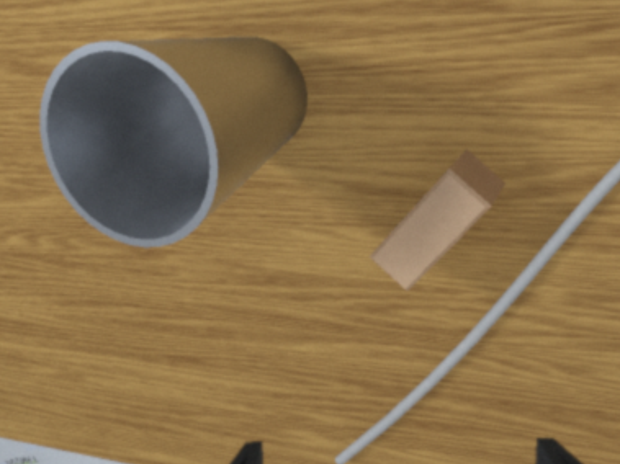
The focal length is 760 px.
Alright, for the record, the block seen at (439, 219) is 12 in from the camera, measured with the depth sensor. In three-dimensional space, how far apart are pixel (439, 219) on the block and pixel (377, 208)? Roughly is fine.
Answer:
around 2 in
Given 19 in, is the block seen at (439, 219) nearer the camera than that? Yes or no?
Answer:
yes
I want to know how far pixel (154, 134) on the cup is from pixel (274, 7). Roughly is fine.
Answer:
around 3 in
